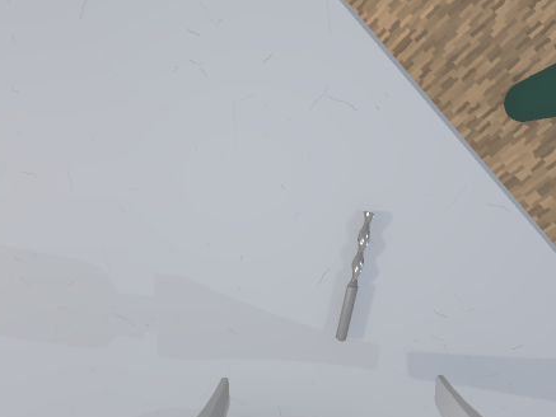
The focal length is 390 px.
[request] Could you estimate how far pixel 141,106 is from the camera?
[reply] I'd estimate 19.6 cm.
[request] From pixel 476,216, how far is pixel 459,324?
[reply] About 5 cm, straight-line.
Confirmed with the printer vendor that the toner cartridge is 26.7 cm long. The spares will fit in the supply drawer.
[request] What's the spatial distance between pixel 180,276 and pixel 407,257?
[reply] 11.7 cm
